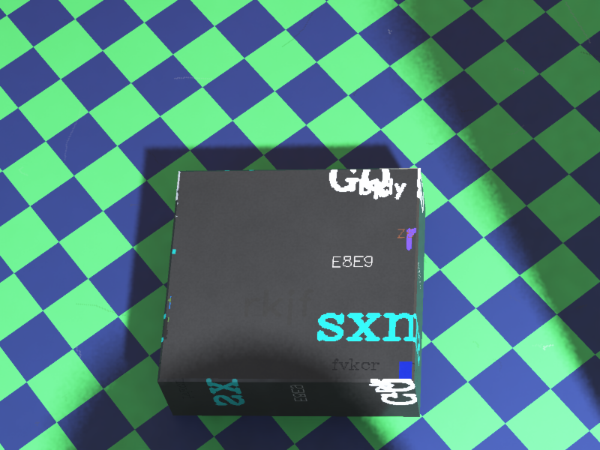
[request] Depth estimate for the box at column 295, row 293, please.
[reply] ~59.6 centimeters
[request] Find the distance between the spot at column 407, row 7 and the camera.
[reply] ~68 centimeters
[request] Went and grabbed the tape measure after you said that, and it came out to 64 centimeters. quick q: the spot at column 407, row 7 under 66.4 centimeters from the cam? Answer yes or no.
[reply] yes
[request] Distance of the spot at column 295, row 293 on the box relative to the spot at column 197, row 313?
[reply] ~3.1 centimeters
